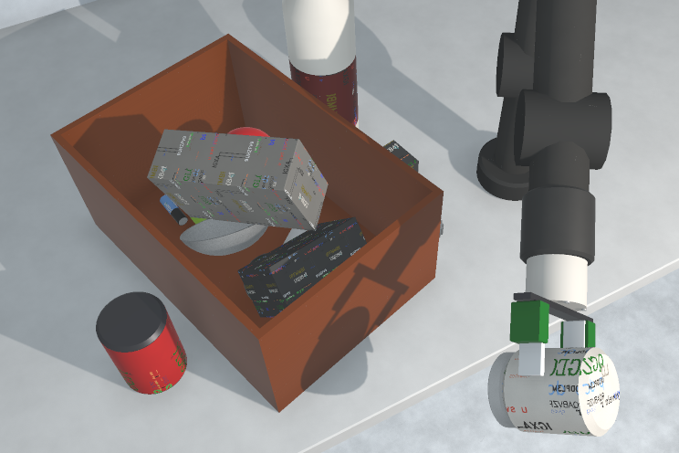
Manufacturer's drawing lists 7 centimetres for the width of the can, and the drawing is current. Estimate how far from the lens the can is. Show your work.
Real span = 7.0 cm (as stated)
Edge pixels: (111, 358), (173, 327)
Apparent span = √((173 - 111)² + (358 - 327)²) = 69 px
Focal length ≈ 740 px
Distance = focal length · real span / apparent span = 740 · 7.0 / 69 = 75.1 cm
